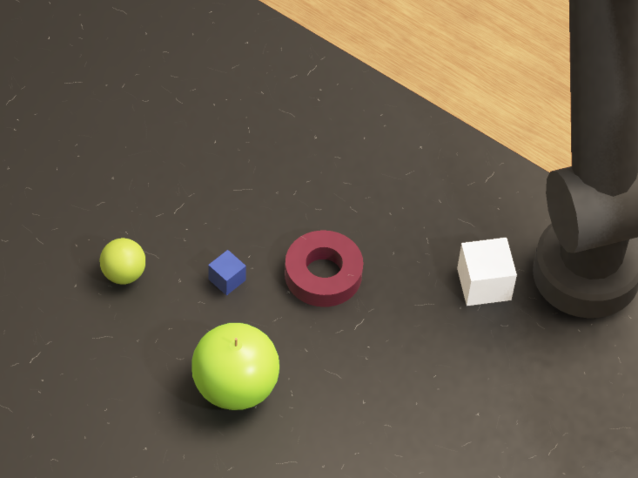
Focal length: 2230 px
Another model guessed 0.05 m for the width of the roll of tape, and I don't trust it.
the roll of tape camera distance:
1.91 m
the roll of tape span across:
0.07 m
